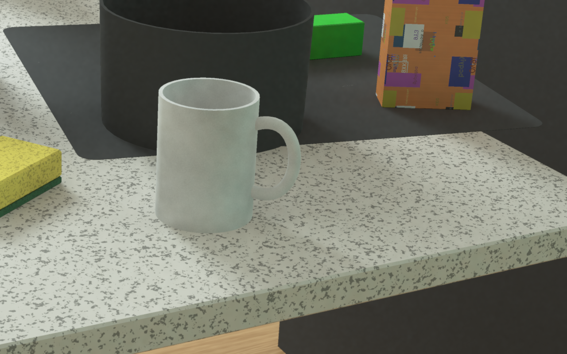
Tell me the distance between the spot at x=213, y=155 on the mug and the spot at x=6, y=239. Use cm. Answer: 16.8
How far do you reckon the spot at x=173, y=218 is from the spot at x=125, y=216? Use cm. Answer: 4.3
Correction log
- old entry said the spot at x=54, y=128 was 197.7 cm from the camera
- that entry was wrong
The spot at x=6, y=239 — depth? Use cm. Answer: 96.6
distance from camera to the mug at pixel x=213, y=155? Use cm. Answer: 97.4
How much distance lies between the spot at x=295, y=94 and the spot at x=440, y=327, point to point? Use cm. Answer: 84.4
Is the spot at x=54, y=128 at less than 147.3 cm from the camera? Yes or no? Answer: yes
